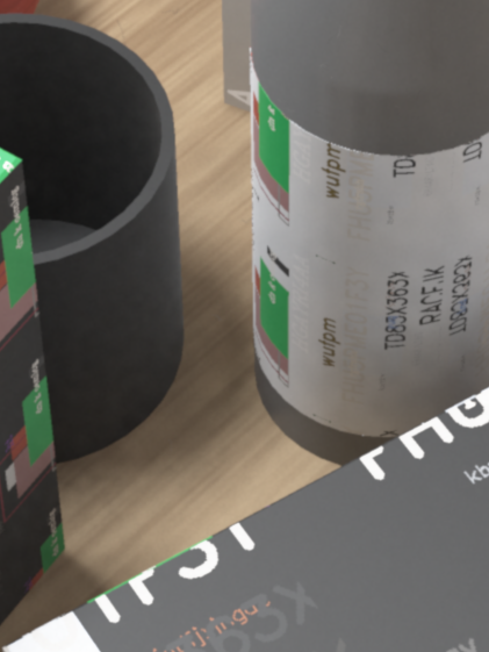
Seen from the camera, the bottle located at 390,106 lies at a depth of 56.7 cm.
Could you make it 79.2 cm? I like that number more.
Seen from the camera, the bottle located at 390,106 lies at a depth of 56.7 cm.
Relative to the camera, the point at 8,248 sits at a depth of 56 cm.
